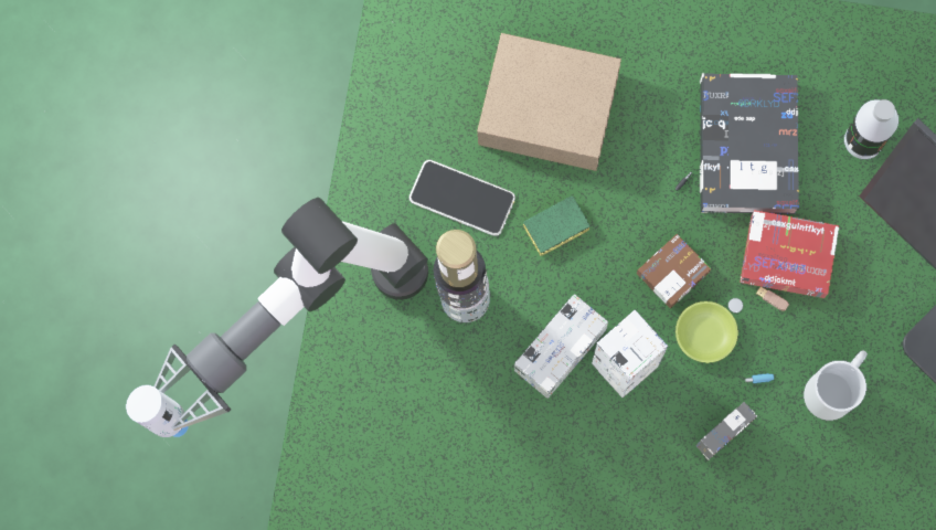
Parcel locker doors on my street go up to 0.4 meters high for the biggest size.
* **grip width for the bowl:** 0.09 meters
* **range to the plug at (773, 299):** 2.72 meters
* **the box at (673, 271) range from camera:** 2.71 meters
